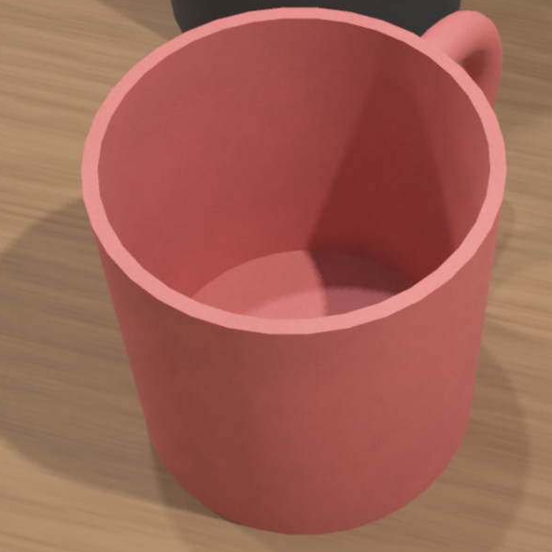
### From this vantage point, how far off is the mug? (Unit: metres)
0.324

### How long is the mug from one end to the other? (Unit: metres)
0.115

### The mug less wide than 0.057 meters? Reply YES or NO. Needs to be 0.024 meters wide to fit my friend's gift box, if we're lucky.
NO

